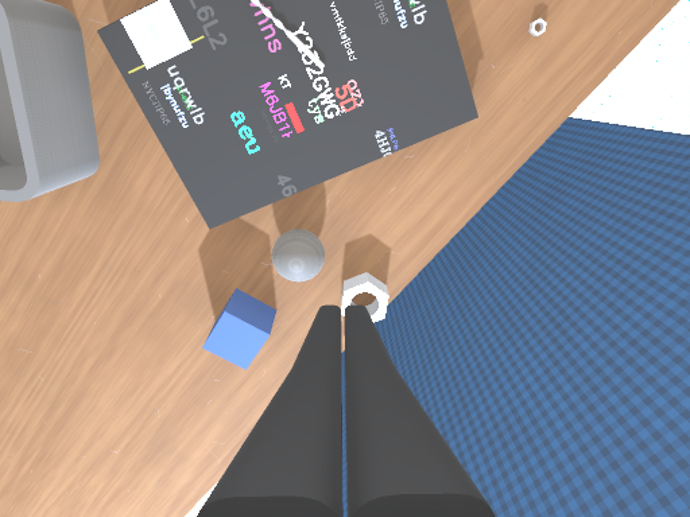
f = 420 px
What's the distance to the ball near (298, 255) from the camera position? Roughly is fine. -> 32 cm
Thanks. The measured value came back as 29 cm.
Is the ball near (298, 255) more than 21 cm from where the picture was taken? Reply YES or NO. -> YES
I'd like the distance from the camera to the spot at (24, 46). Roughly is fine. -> 22 cm
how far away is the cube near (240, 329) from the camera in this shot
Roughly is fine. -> 31 cm
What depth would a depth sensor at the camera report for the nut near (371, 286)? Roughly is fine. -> 32 cm
